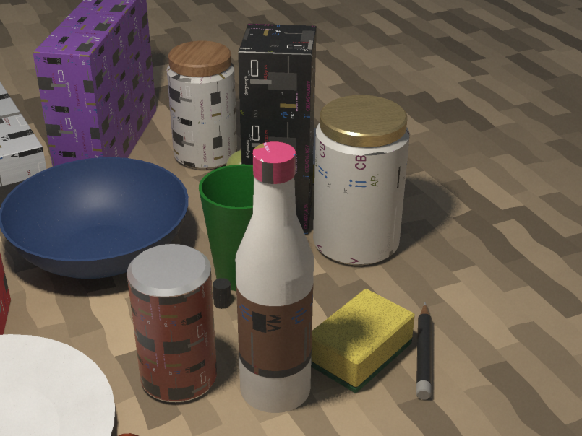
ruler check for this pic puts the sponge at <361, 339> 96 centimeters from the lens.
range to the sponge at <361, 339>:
96 centimeters
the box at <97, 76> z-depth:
121 centimeters
